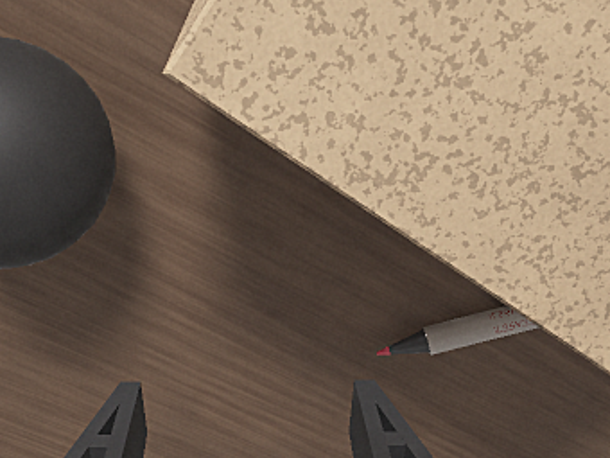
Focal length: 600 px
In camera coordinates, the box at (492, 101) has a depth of 0.096 metres.
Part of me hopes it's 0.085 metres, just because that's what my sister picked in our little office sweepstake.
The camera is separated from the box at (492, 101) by 0.096 metres.
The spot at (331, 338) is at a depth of 0.208 metres.
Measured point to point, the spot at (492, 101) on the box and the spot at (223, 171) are 0.095 metres apart.
